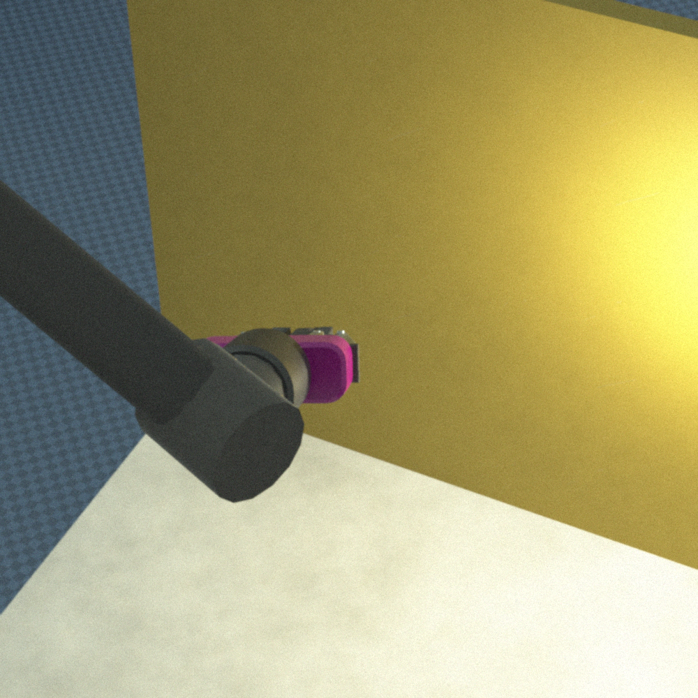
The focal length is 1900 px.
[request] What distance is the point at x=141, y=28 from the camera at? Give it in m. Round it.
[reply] 1.44
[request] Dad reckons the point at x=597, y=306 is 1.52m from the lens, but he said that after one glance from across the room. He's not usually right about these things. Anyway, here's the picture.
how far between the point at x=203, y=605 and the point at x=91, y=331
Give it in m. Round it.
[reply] 0.64
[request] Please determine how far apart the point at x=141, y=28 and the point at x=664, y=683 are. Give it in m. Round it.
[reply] 0.64
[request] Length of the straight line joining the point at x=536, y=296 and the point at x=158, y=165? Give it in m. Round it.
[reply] 0.33
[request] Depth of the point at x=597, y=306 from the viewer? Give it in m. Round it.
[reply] 1.4
